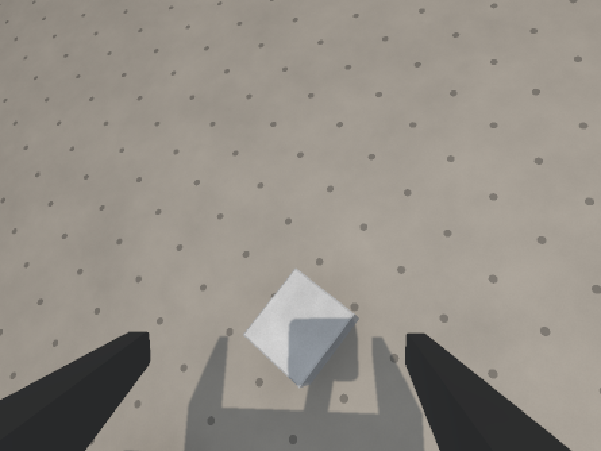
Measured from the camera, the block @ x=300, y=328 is 23 centimetres away.
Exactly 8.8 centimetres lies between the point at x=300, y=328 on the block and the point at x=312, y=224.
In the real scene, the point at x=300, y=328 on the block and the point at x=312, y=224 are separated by 8.8 centimetres, point to point.
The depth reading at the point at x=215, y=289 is 28.9 centimetres.
